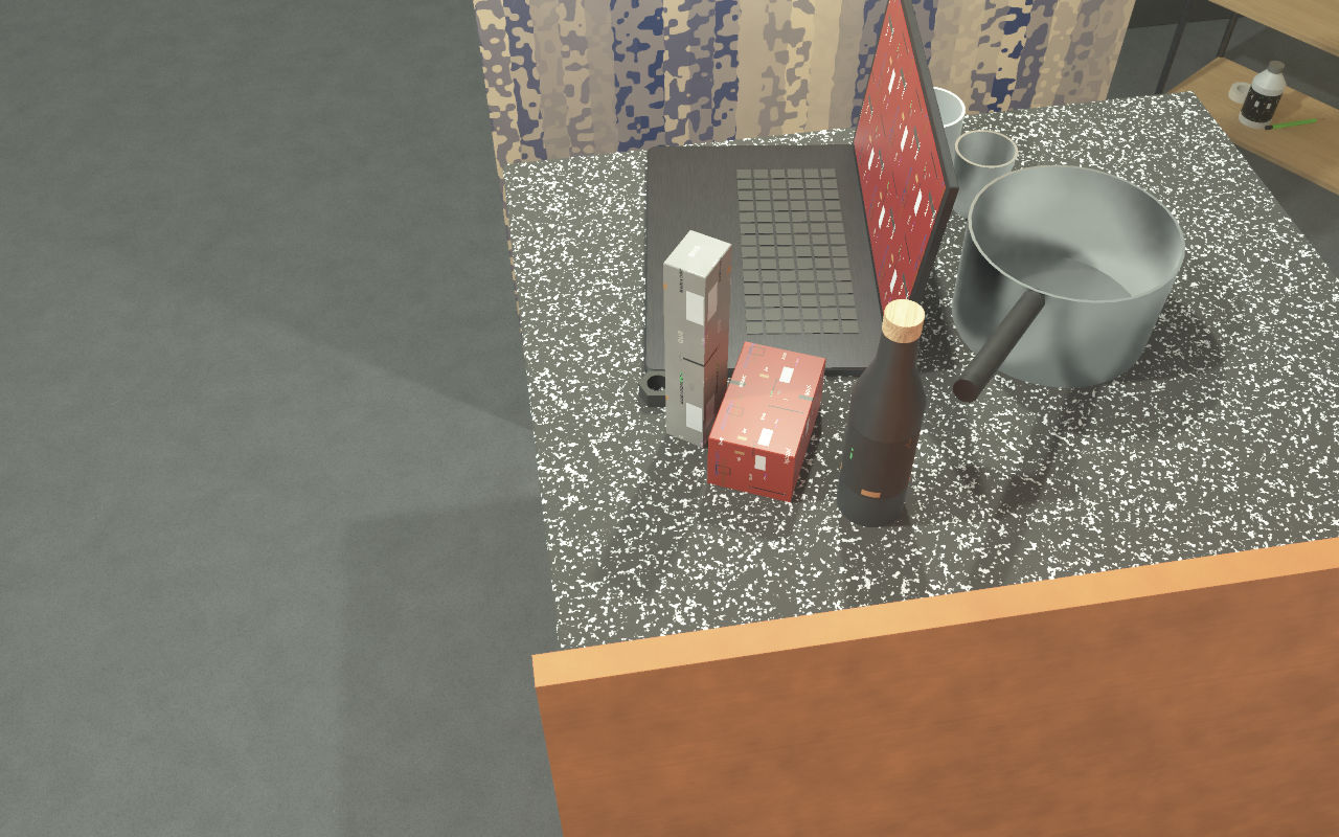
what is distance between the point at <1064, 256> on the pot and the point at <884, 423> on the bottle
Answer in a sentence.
Going straight from the point at <1064, 256> on the pot to the point at <884, 423> on the bottle covers 44.7 cm.
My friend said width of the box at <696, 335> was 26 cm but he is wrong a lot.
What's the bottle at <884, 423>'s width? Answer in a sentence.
In reality, the bottle at <884, 423> is 5.8 cm wide.
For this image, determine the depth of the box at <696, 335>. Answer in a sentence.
Measured from the camera, the box at <696, 335> is 102.8 cm away.
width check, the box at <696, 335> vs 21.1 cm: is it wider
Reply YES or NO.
NO
